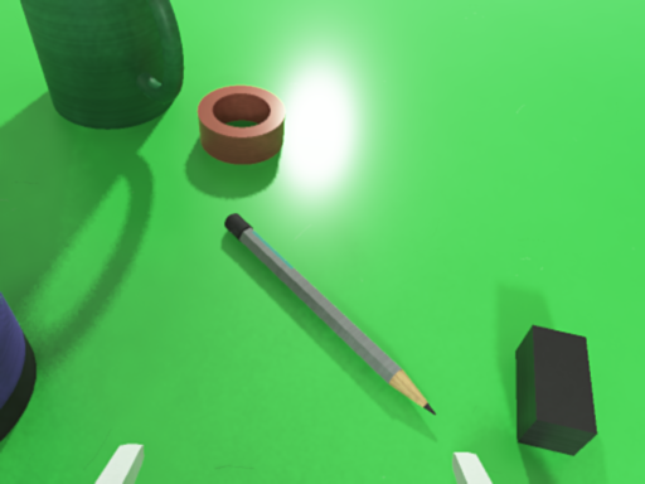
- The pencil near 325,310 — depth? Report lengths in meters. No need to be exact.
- I'd estimate 0.24 m.
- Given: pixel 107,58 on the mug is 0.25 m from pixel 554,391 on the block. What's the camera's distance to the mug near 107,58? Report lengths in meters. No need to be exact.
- The depth is 0.28 m.
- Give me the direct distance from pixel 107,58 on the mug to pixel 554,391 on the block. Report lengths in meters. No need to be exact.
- I get 0.25 m.
